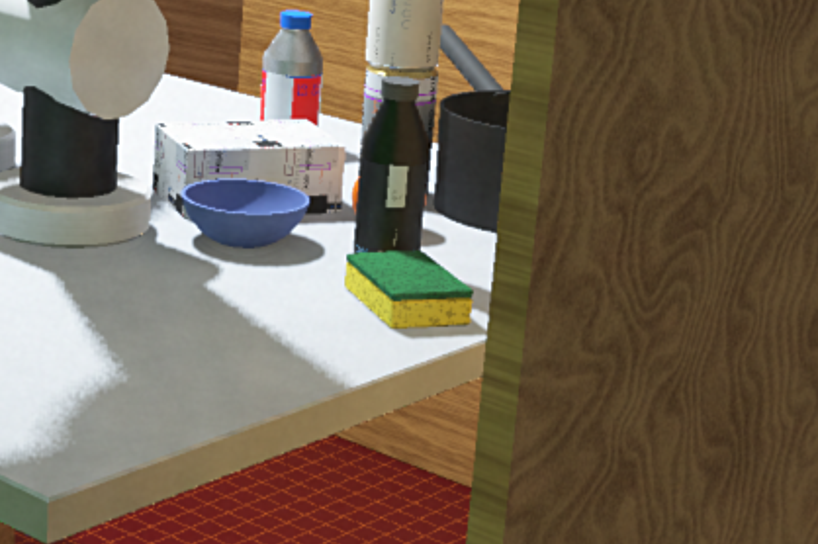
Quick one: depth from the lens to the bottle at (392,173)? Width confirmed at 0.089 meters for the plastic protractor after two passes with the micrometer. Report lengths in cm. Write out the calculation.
Physical size: about 5.1 cm
Edges: (361, 162), (426, 168)
Apparent size = sqrt((426 - 361)^2 + (168 - 162)^2) = 65 px
Focal length: about 1970 px
Distance from the camera = focal length * physical size / apparent size = 1970 * 5.1 / 65 = 154.6 cm
